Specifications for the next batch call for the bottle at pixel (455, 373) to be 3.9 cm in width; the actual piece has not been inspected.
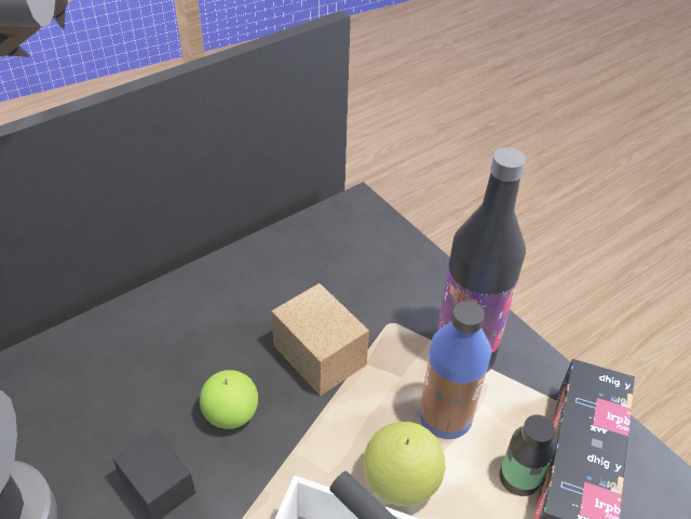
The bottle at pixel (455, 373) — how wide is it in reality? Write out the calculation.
Distance from the camera ≈ 75.3 cm
Opposite edges: (428, 364), (485, 375)
Size in the image = √((485 − 428)² + (375 − 364)²) = 58 px
Focal length ≈ 740 px
Real size = distance from the camera × size in the image ÷ focal length = 75.3 × 58 ÷ 740 = 5.9 cm
